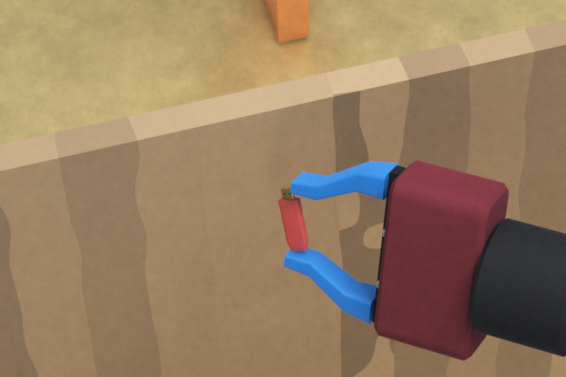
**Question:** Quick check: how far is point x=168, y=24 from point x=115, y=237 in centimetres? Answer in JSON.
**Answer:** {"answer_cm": 140.2}

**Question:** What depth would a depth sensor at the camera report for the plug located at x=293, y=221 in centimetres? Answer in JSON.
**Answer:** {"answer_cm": 116.6}

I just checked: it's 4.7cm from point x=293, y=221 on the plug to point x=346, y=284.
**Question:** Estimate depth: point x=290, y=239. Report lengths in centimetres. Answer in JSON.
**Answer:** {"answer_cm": 111.3}

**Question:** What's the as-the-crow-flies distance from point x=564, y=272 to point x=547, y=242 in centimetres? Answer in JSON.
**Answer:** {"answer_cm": 2.2}

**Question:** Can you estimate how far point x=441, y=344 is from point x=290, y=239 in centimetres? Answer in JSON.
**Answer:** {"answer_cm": 10.8}

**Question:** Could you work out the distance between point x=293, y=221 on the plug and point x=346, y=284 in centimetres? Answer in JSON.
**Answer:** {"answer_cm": 4.7}

